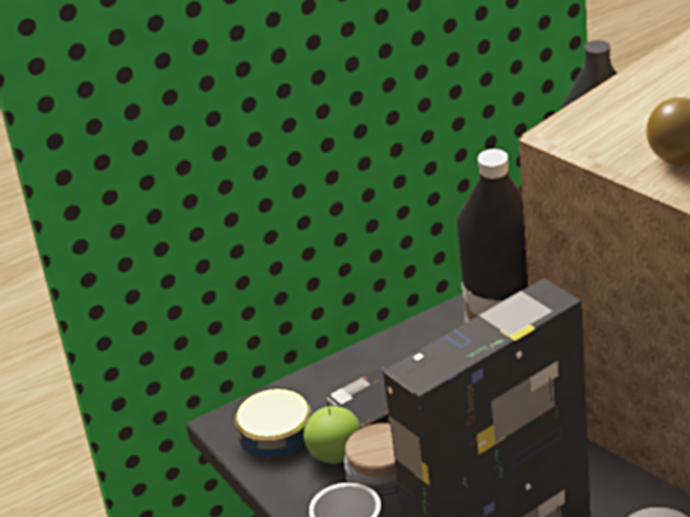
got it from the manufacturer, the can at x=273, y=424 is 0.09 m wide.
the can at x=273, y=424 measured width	0.09 m
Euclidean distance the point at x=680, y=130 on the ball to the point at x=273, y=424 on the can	0.68 m
